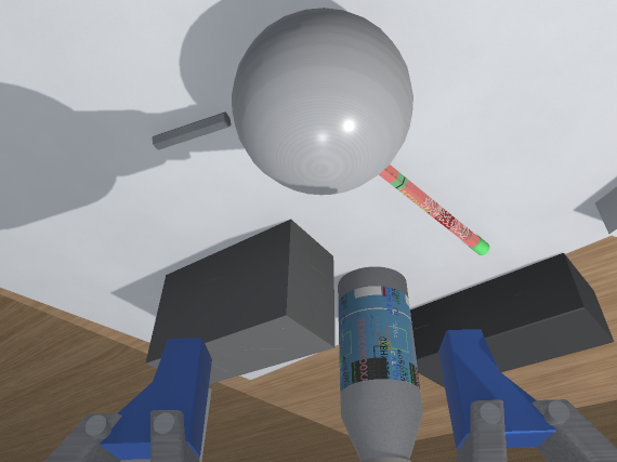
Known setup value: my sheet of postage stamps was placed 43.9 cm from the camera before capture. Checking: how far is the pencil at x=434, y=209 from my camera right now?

27 cm

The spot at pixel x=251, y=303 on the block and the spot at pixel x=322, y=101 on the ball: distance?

14.7 cm

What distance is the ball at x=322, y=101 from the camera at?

15.3 cm

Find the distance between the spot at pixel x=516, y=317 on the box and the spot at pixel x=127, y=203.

24.6 cm

